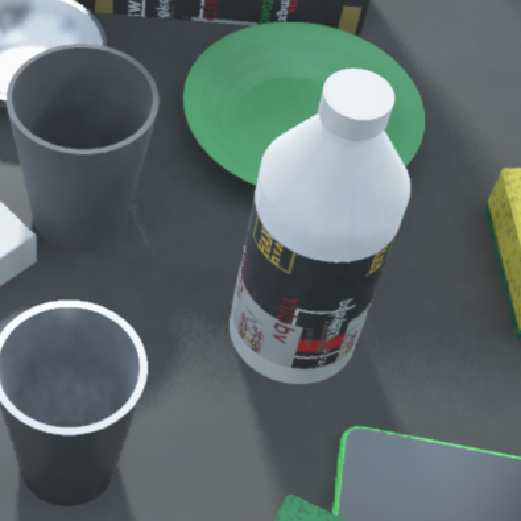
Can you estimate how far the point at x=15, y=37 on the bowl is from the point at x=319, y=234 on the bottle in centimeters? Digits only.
31.4

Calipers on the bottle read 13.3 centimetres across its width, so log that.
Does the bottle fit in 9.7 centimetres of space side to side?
no

